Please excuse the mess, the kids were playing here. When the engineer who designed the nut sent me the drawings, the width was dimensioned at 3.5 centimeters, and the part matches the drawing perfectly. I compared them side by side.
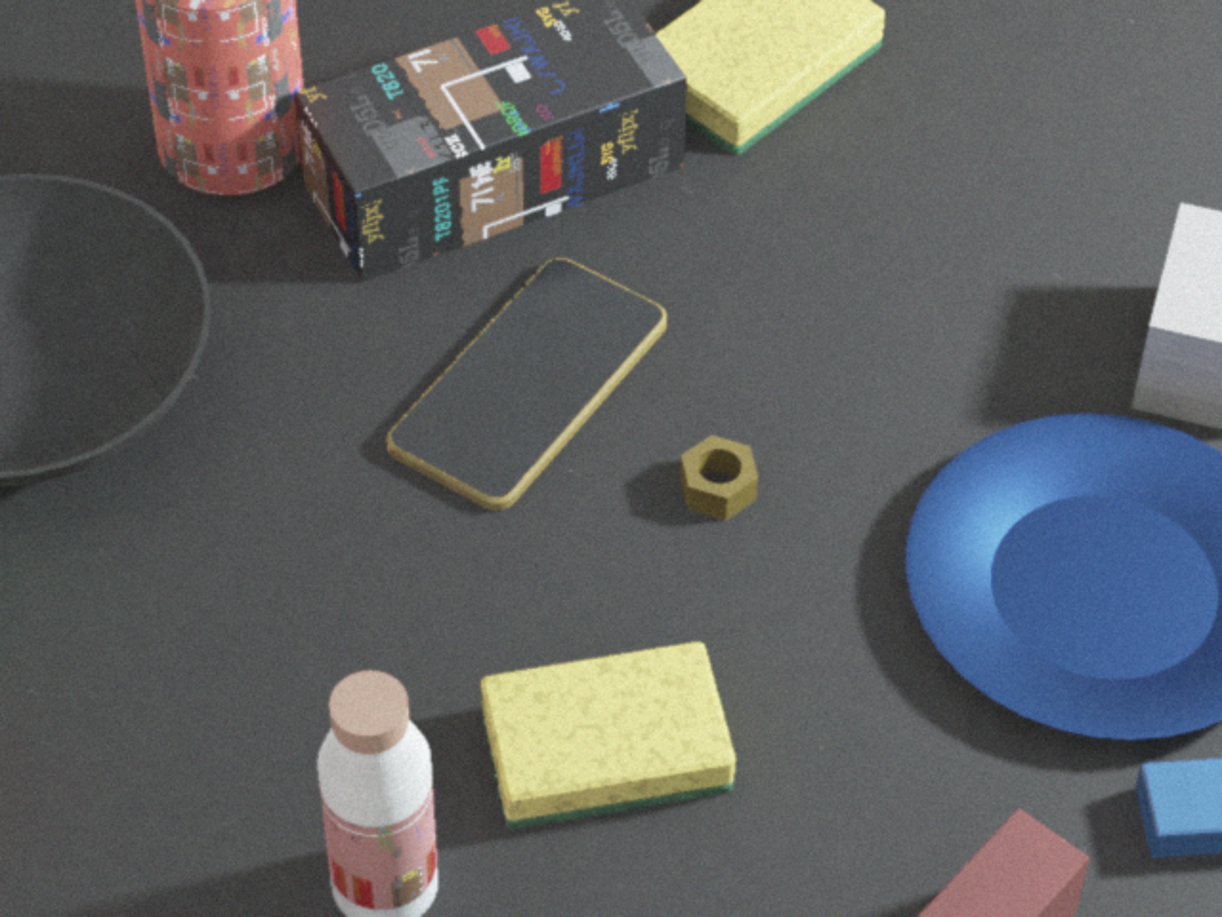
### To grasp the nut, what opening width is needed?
3.5 centimeters

